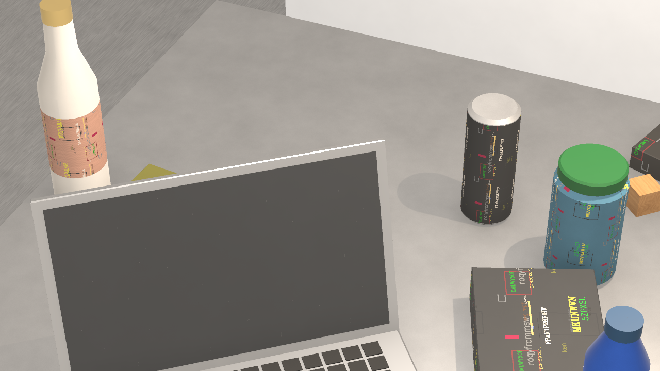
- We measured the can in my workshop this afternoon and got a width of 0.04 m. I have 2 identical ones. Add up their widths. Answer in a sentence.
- Going by the figure you gave, it's 0.08 m.
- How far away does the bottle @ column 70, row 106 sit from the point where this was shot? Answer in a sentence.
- It's 1.08 m away.
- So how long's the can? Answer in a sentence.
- It's 0.11 m long.
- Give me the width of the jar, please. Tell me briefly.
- 0.05 m wide.
